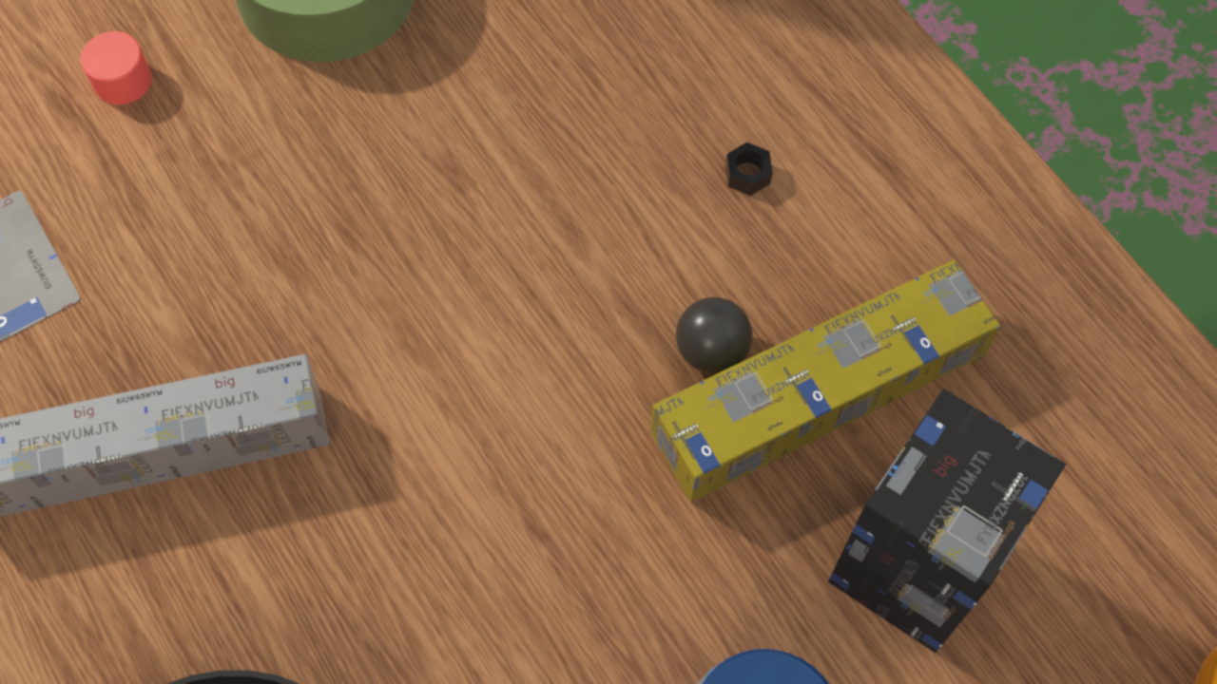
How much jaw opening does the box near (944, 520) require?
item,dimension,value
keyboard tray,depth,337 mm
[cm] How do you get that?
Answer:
Distance from the camera ≈ 72.4 cm
Edges: (880, 480), (1005, 561)
Size in pixels = √((1005 - 880)² + (561 - 480)²) = 149 px
Focal length ≈ 1580 px
Physical size = distance from the camera · size in pixels / focal length = 72.4 · 149 / 1580 = 6.8 cm
